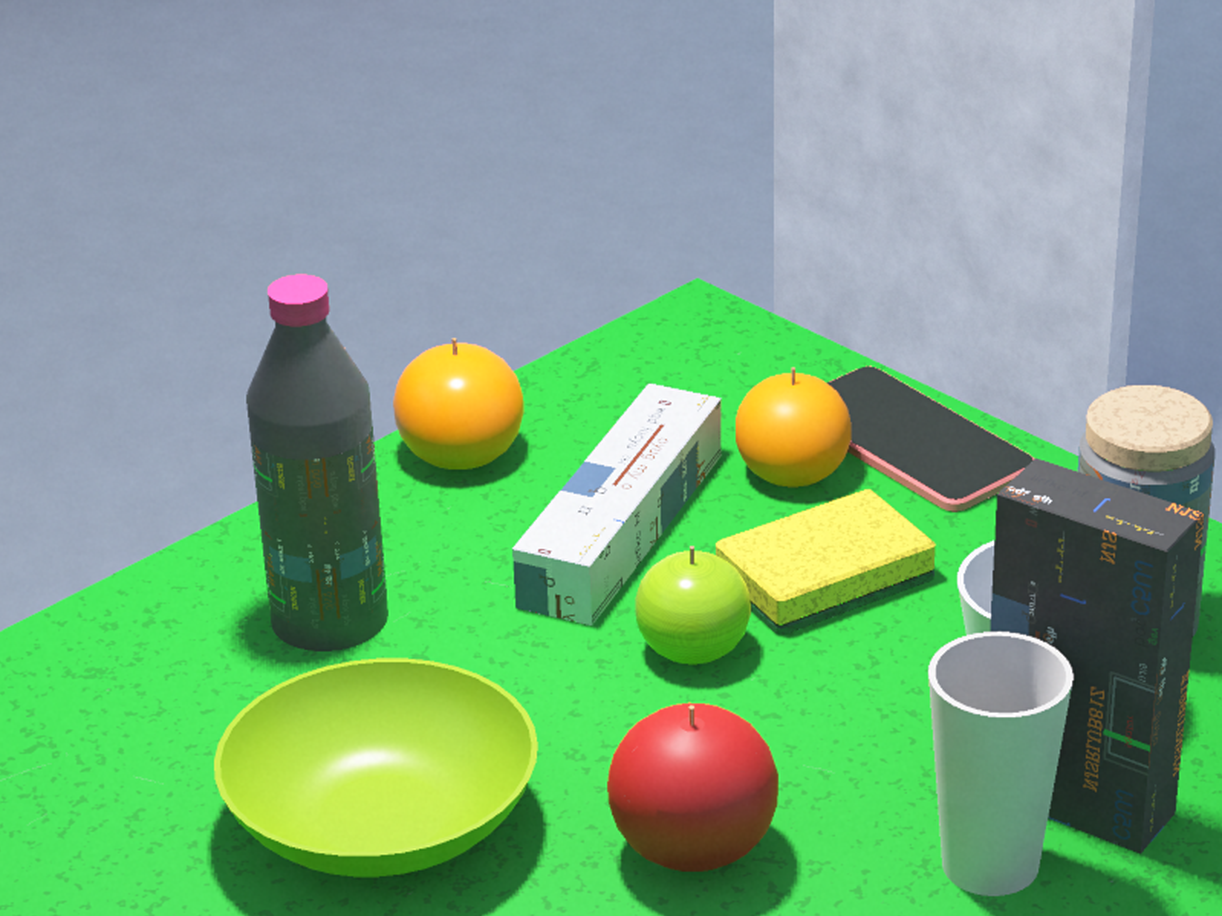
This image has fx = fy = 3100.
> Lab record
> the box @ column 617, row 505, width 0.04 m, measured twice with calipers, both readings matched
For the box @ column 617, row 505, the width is 0.04 m.
